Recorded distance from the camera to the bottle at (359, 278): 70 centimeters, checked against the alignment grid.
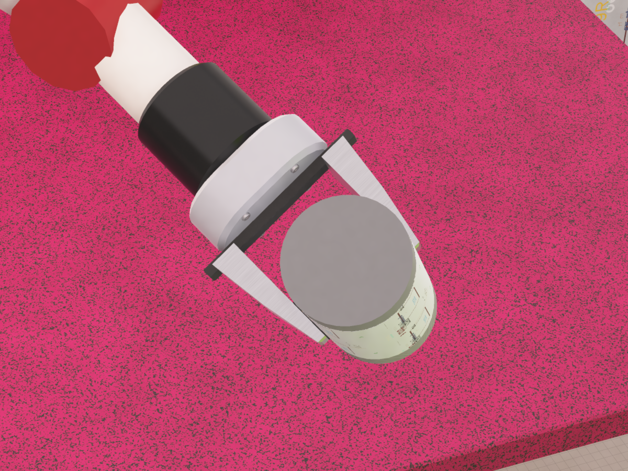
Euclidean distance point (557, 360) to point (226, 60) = 49.8 centimeters.
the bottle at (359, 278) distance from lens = 70 centimeters.
